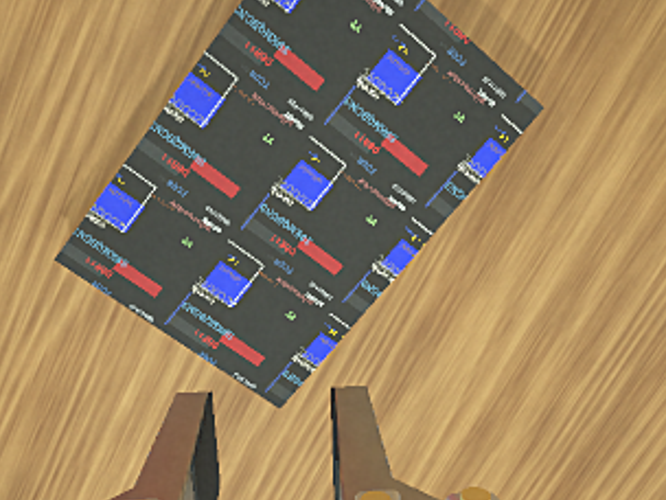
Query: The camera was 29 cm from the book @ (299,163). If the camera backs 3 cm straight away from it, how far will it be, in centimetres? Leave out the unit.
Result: 32
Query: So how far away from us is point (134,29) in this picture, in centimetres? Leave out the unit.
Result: 28.8
